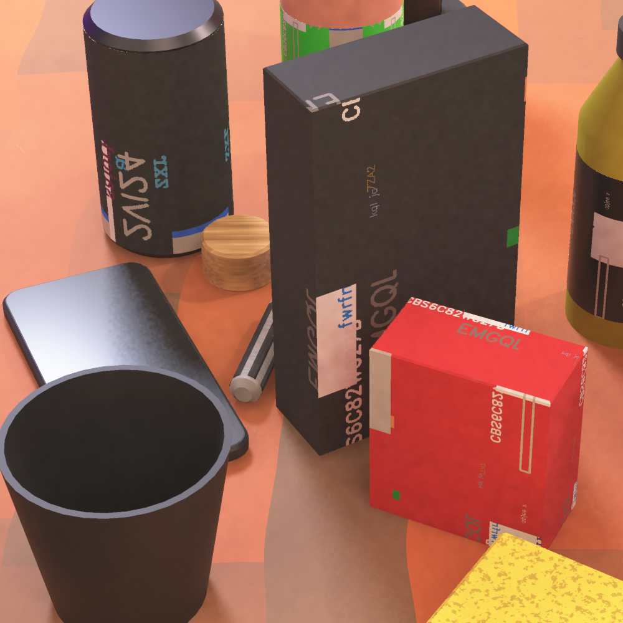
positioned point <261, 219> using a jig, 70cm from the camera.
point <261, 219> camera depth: 70cm
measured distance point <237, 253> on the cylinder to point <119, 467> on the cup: 12.5cm
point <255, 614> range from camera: 56.8cm
